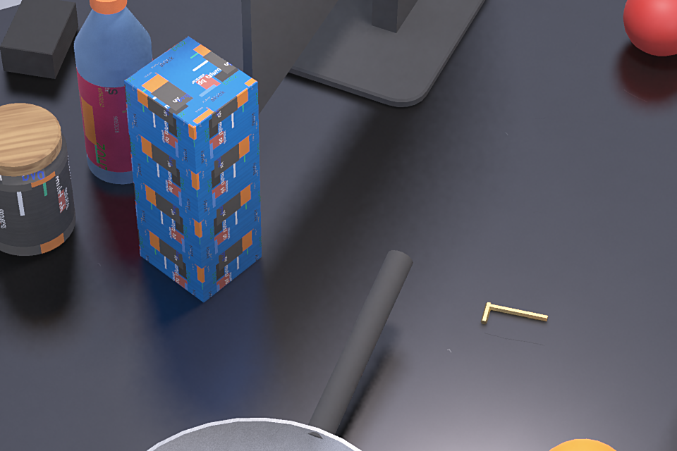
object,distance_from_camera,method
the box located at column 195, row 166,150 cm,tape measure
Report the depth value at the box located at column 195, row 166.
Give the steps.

Distance from the camera = 150.0 cm (your figure)
There's nothing to calculate: the depth is 150.0 cm.
